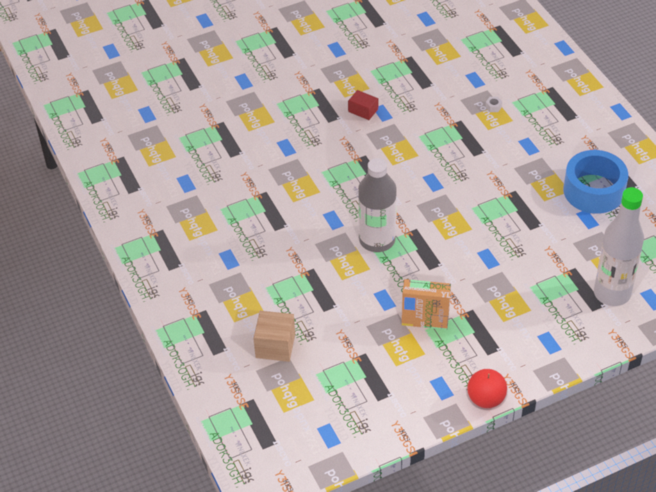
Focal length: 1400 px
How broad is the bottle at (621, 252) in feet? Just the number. 0.2
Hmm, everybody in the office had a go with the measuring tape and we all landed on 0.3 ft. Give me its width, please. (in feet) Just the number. 0.3
